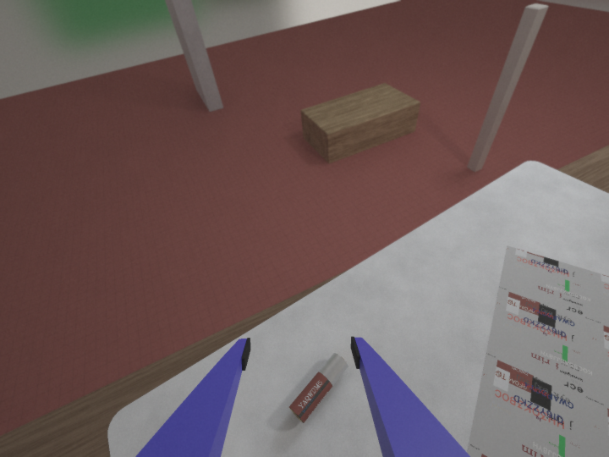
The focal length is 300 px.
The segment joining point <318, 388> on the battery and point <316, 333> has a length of 4.8 cm.
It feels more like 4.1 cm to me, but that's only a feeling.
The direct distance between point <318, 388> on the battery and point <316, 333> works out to 4.8 cm.
